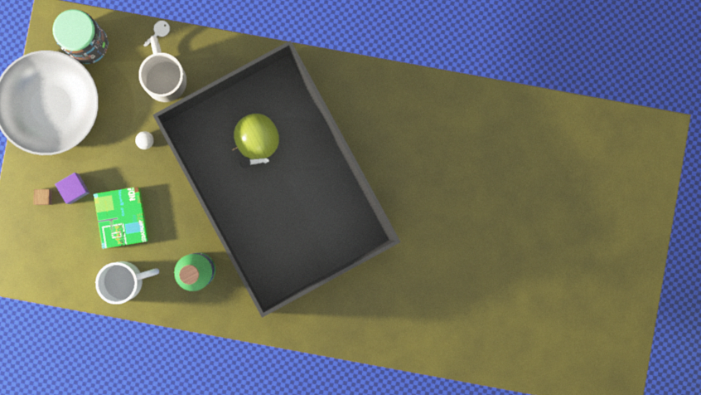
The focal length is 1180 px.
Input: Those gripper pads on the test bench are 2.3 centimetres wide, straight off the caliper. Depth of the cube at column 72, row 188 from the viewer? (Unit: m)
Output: It's about 2.04 meters away.
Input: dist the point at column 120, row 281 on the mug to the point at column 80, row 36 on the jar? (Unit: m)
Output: 0.43 meters
